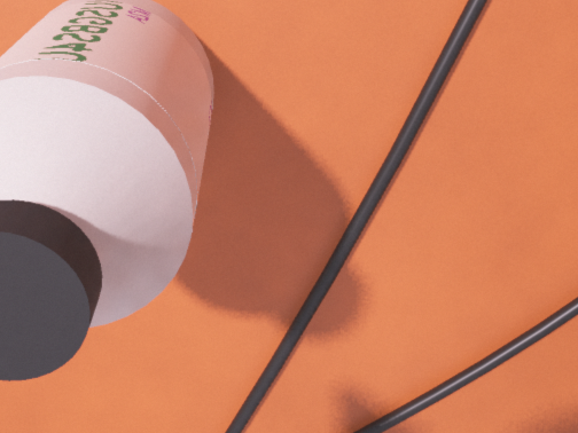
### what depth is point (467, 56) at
27 centimeters

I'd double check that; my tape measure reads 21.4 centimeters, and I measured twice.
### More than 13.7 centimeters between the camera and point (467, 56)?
Yes

